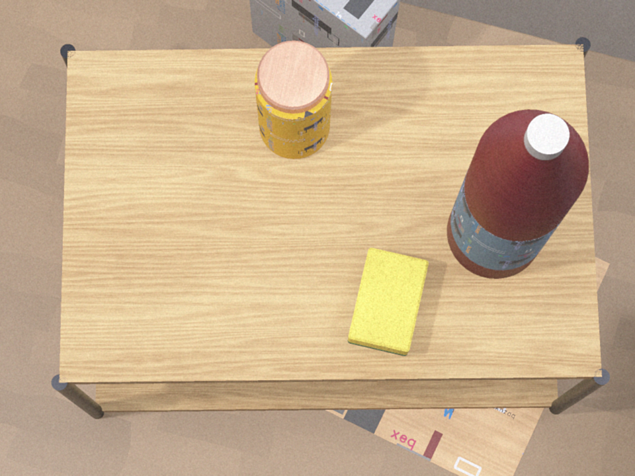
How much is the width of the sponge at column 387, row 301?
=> The sponge at column 387, row 301 has a width of 0.055 m.
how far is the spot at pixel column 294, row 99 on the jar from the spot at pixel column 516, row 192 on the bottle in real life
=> Going straight from the spot at pixel column 516, row 192 on the bottle to the spot at pixel column 294, row 99 on the jar covers 0.225 m.
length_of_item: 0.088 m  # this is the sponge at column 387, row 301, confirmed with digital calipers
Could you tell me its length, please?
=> The overall length of the sponge at column 387, row 301 works out to 0.088 m.
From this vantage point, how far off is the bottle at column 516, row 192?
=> The bottle at column 516, row 192 sits 1.105 m from the camera.
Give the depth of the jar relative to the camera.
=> In camera coordinates, the jar has a depth of 1.233 m.
